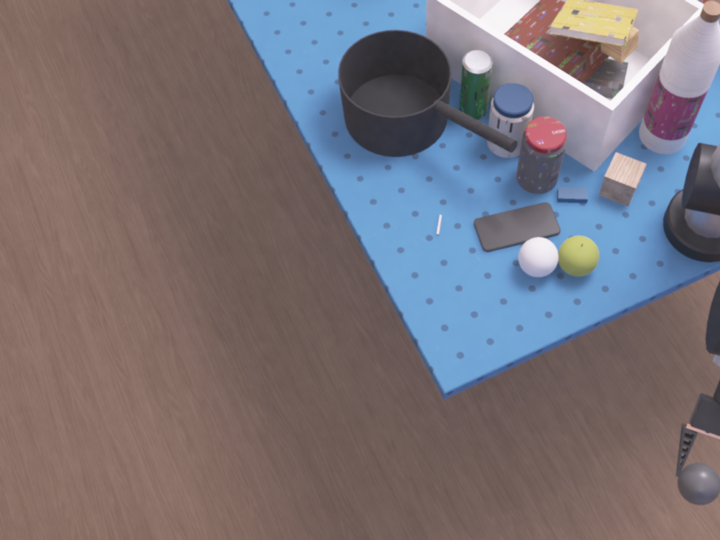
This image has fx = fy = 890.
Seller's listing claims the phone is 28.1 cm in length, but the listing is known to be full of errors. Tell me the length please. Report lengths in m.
0.142 m
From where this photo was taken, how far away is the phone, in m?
1.553 m
